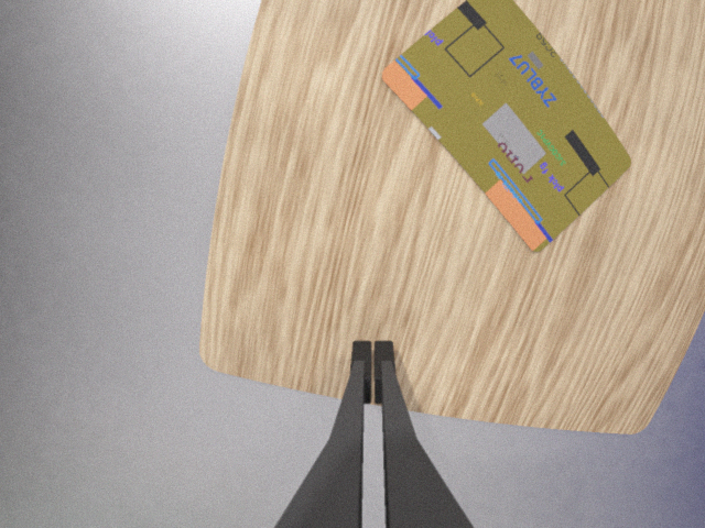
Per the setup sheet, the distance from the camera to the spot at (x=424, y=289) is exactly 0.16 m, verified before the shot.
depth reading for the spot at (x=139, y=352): 0.17 m.
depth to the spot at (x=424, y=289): 0.16 m.
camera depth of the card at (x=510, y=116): 0.14 m.
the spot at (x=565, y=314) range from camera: 0.16 m.
